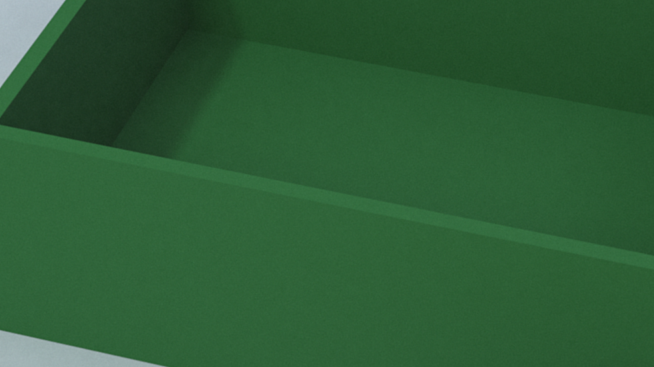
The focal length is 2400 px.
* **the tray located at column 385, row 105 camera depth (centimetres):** 53
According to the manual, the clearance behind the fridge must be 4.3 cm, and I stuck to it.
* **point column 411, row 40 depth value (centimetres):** 53.6
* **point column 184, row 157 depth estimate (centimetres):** 51.2
